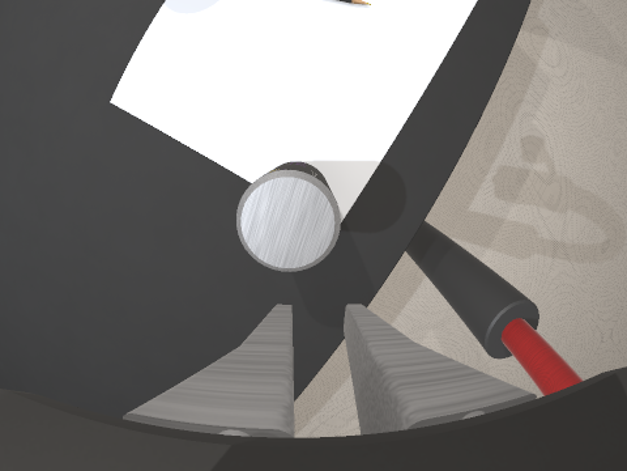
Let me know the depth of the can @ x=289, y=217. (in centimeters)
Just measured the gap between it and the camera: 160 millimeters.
16
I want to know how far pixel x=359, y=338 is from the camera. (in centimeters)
6.8
